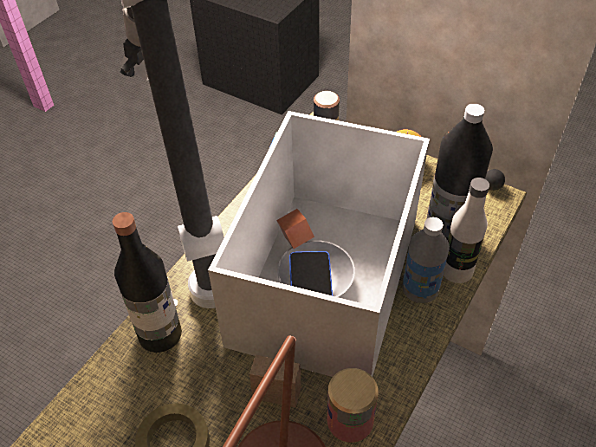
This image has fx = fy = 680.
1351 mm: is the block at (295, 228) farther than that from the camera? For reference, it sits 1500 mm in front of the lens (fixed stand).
yes
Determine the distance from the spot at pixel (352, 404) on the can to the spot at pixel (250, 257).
~399 mm
